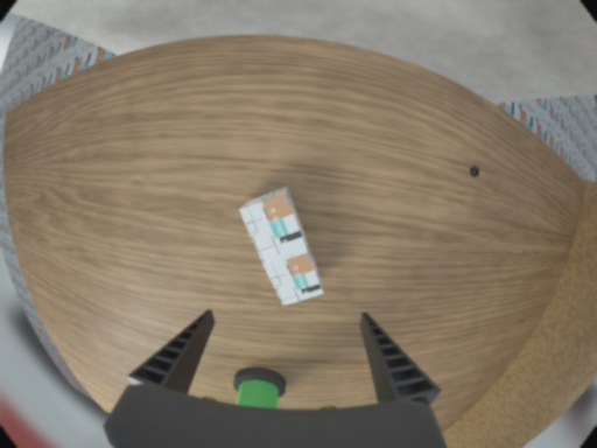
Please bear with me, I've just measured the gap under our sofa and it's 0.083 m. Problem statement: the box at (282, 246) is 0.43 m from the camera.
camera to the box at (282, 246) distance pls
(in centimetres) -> 43 centimeters
